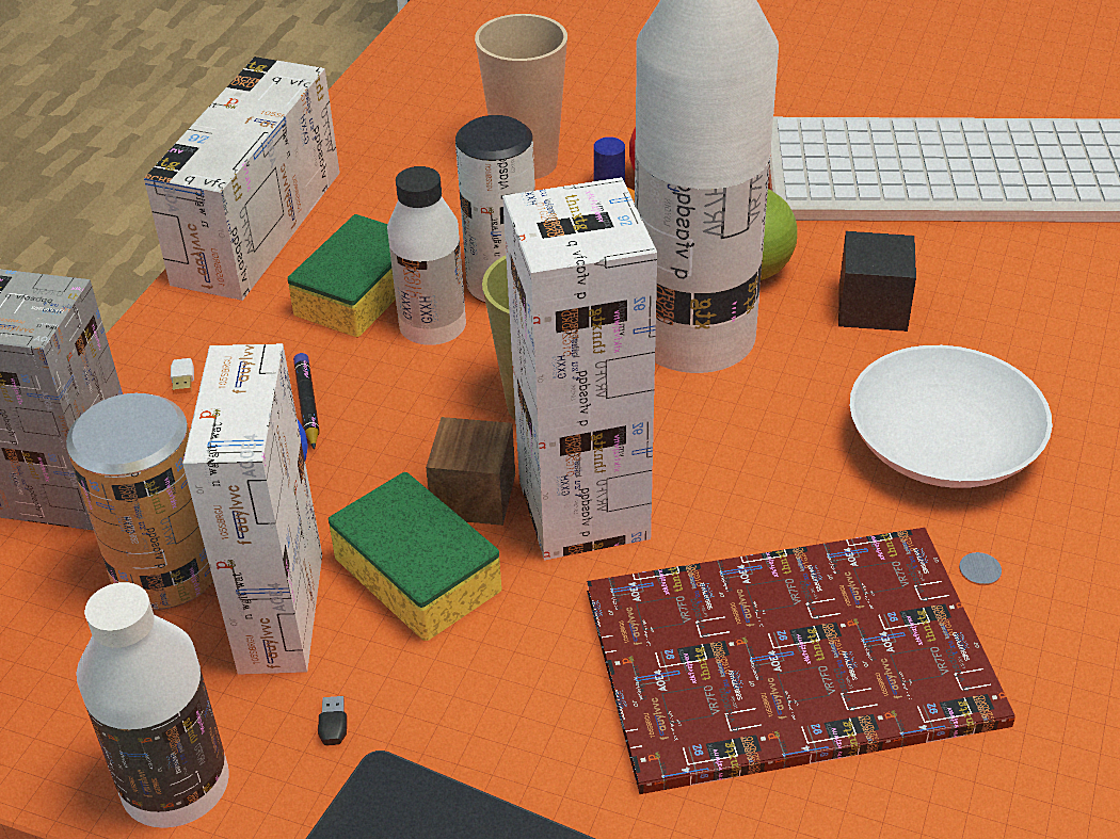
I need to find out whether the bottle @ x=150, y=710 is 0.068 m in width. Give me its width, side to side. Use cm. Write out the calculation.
Distance ~ 79.5 cm
Edge pixels: (91, 723), (205, 685)
Apparent size = sqrt((205 - 91)**2 + (723 - 685)**2) = 120 px
Focal length ~ 1590 px
Physical size = distance * apparent size / focal length = 79.5 * 120 / 1590 = 6.0 cm
